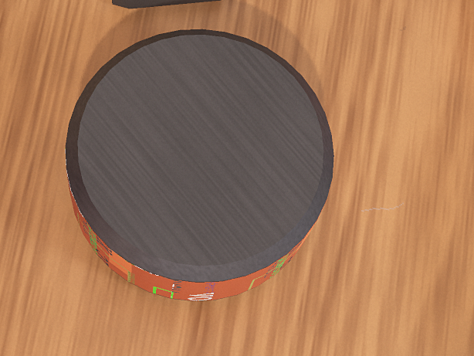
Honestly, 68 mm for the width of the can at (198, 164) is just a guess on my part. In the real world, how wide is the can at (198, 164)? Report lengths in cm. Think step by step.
Depth ≈ 33.4 cm
Edge pixels: (75, 103), (314, 223)
Size in the image = sqrt((314 - 75)^2 + (223 - 103)^2) = 267 px
Focal length ≈ 1070 px
Real size = depth * size in the image / focal length = 33.4 * 267 / 1070 = 8.3 cm
